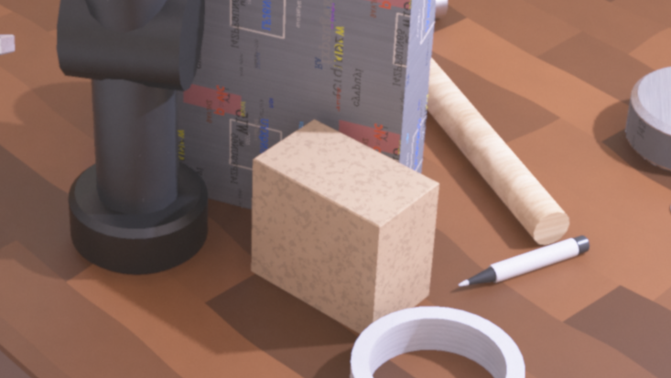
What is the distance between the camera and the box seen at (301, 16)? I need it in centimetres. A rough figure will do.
103 centimeters
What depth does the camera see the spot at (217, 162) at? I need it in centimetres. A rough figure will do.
112 centimeters
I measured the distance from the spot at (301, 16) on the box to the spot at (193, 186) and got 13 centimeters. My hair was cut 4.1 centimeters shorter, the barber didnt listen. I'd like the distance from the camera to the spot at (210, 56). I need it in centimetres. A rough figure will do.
106 centimeters
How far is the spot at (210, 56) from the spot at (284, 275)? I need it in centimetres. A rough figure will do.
14 centimeters
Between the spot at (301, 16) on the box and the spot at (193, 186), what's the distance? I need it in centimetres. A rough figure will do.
13 centimeters
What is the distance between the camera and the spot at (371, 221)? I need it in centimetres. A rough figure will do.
98 centimeters
